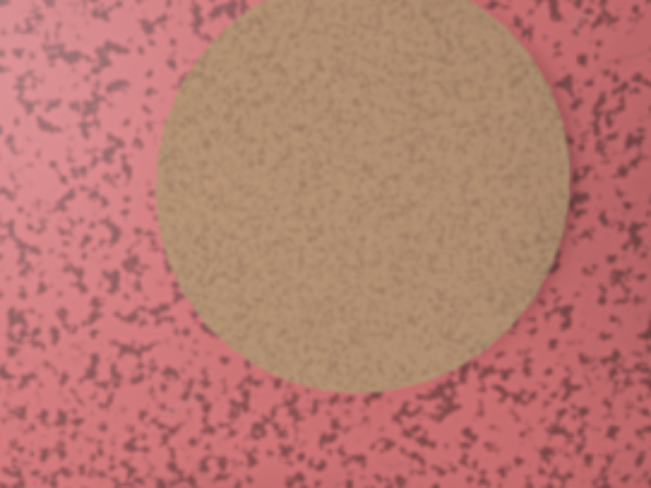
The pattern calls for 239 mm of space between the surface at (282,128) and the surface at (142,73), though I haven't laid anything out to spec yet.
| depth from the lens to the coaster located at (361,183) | 211 mm |
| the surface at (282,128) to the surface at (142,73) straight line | 34 mm |
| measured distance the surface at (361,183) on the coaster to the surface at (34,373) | 92 mm |
